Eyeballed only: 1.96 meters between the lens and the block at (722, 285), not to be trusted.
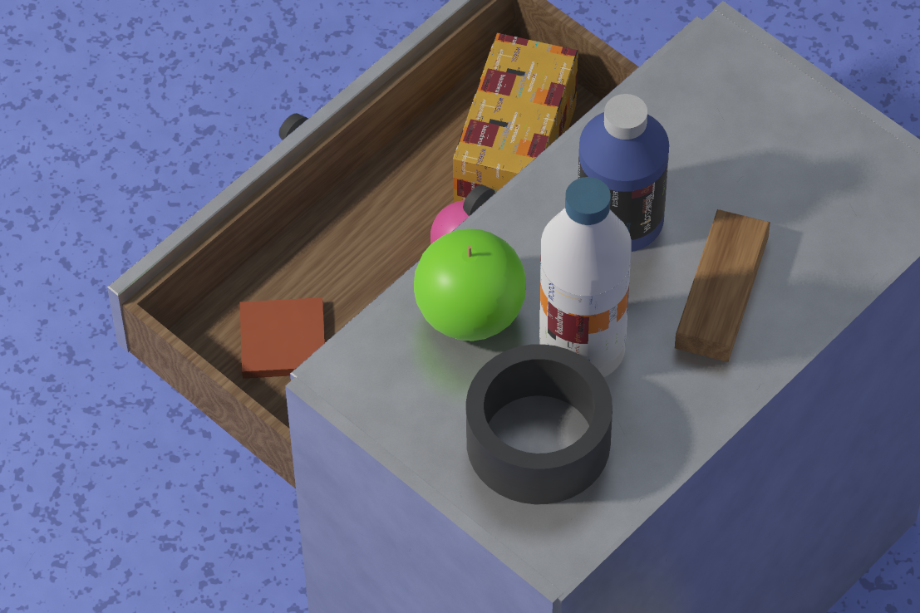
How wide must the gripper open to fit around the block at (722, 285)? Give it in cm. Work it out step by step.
Depth ≈ 236.0 cm
Edge pixels: (695, 276), (750, 294)
Apparent size = √((750 - 695)² + (294 - 276)²) = 58 px
Focal length ≈ 3320 px
Physical size = depth · apparent size / focal length = 236.0 · 58 / 3320 = 4.1 cm
